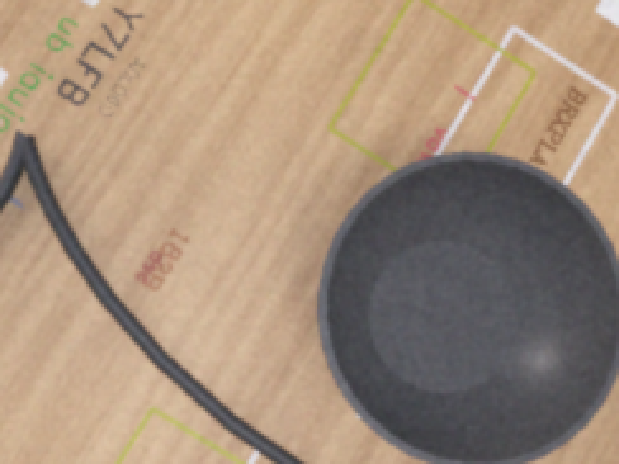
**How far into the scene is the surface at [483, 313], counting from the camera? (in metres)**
About 0.315 metres.

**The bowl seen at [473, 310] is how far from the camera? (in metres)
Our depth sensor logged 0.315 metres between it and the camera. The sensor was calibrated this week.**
0.315 metres.

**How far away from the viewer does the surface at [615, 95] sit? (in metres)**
About 0.342 metres.

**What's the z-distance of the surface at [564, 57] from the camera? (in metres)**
About 0.342 metres.

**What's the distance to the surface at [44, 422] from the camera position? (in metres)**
About 0.29 metres.

